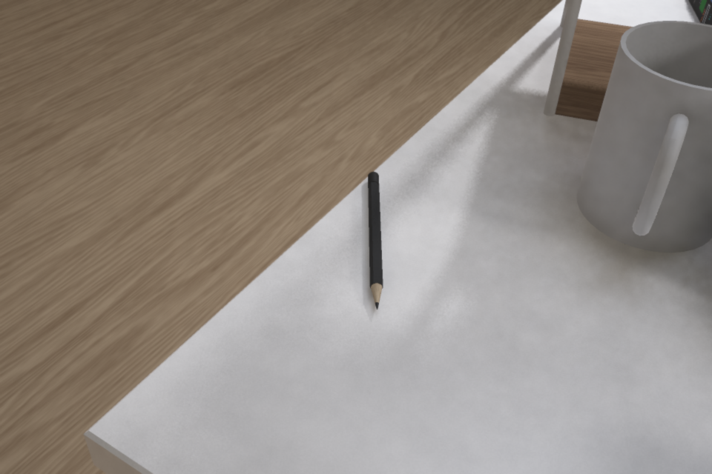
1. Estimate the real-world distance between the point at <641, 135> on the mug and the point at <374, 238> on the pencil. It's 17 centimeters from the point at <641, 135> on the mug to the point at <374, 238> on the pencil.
17 centimeters.
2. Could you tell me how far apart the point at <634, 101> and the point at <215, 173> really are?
154.1 centimeters.
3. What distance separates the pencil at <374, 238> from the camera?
46.2 centimeters.
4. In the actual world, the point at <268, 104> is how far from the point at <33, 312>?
94.4 centimeters.
